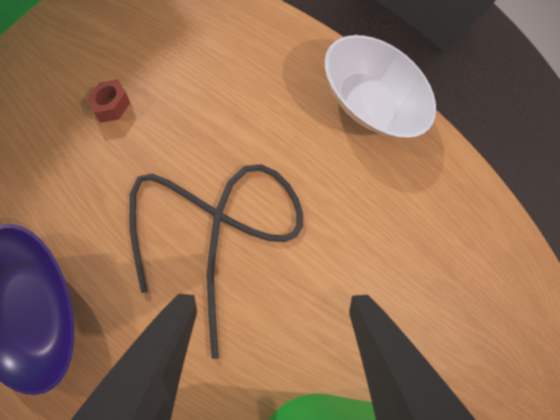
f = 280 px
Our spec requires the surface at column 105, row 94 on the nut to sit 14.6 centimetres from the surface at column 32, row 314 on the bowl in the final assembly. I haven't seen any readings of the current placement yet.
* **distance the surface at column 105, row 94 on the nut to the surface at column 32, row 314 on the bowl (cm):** 19.5
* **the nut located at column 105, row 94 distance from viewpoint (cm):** 19.9
